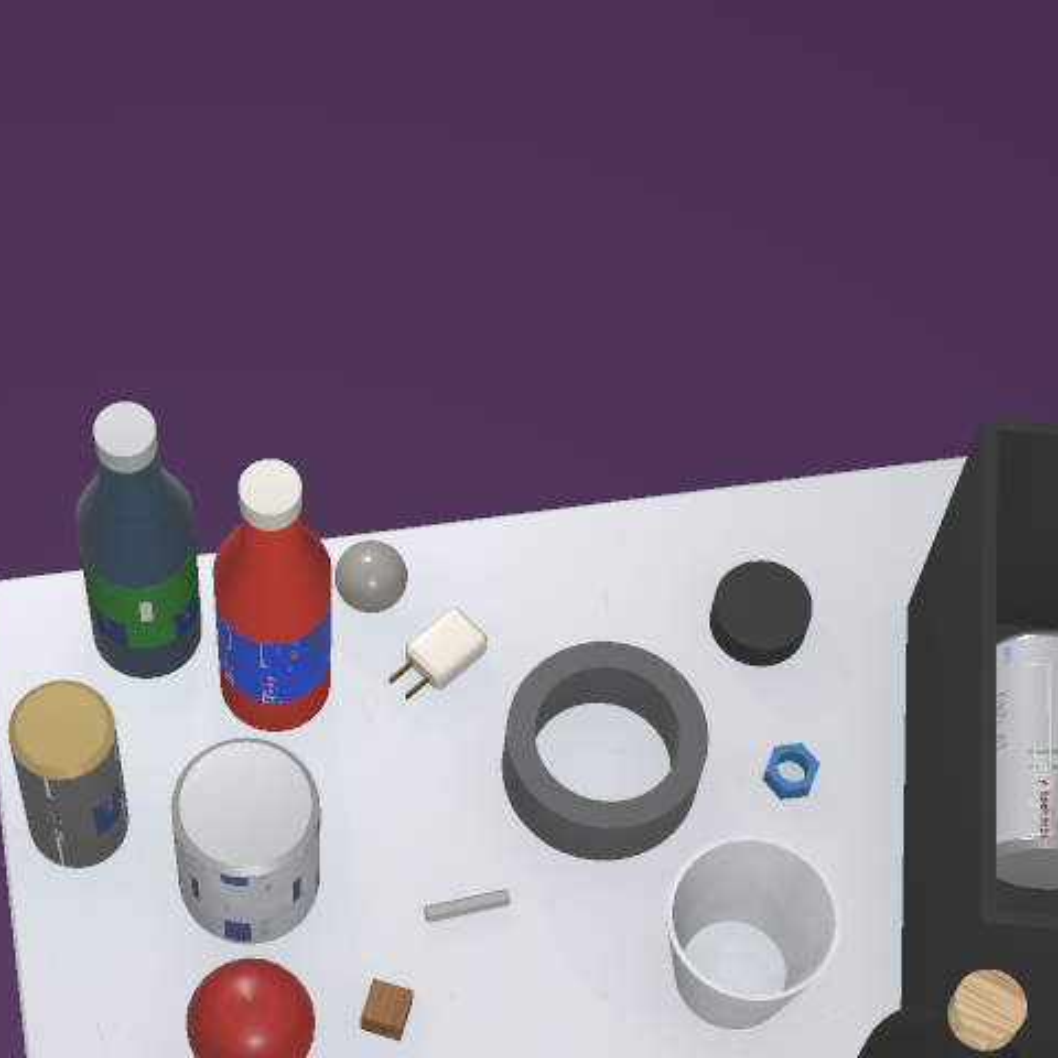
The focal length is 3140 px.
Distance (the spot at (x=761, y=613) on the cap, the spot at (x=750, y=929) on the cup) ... 0.17 meters
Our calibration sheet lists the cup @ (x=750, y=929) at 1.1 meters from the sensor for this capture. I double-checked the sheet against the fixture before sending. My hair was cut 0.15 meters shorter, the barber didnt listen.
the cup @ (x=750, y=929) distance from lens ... 1.1 meters
